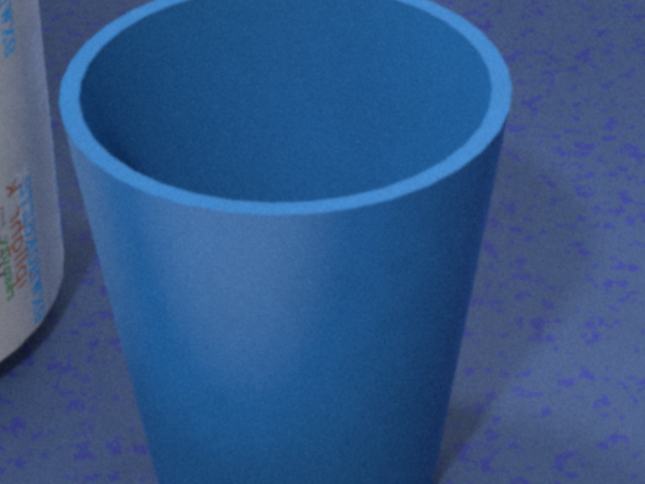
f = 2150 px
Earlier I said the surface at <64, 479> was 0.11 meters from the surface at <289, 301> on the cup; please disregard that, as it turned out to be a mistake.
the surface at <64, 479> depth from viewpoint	0.374 meters.
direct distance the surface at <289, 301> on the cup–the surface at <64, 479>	0.078 meters.
